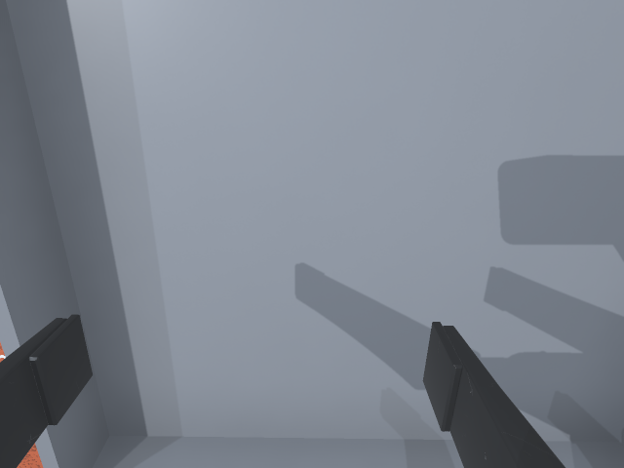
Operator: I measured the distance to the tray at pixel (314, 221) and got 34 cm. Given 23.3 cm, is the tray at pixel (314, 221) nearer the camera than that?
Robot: Nope.
